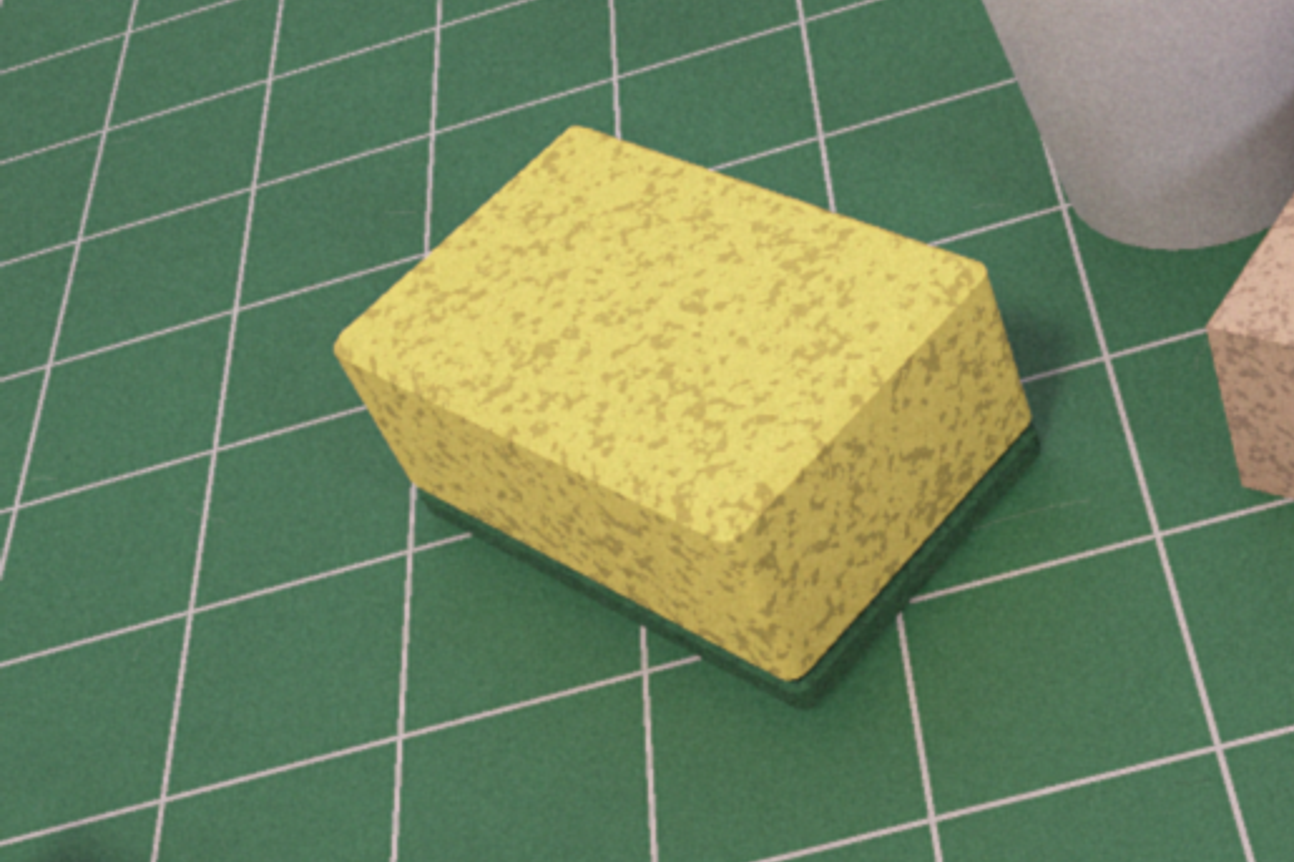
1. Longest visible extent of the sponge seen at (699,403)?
95 millimeters
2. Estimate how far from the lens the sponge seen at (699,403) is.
307 millimeters
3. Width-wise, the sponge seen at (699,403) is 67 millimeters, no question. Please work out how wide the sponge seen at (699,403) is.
67 millimeters
